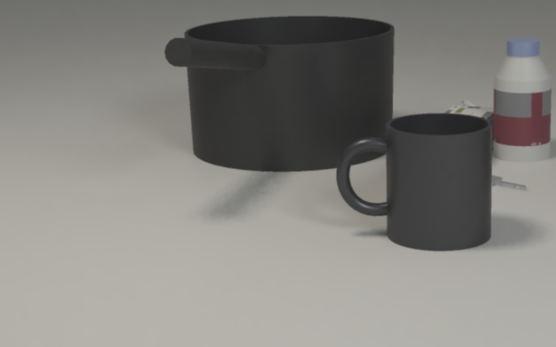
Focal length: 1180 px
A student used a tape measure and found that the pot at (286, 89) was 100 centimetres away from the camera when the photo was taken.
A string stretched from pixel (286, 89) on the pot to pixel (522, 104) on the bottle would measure 20 centimetres.
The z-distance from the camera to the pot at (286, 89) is 100 centimetres.
